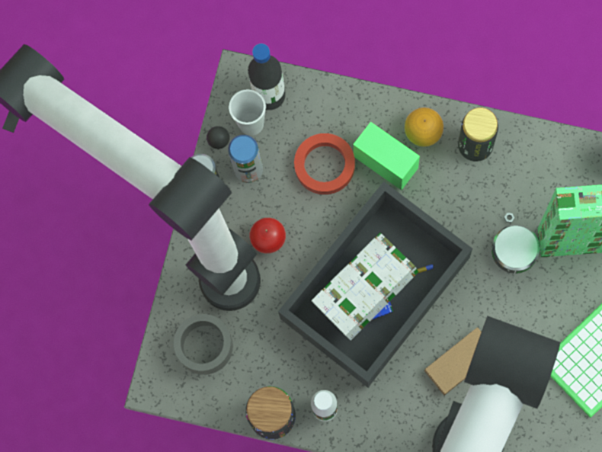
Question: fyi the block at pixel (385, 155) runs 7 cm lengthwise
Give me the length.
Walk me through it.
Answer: True span = 7.0 cm (given)
Answer: 7.0 cm
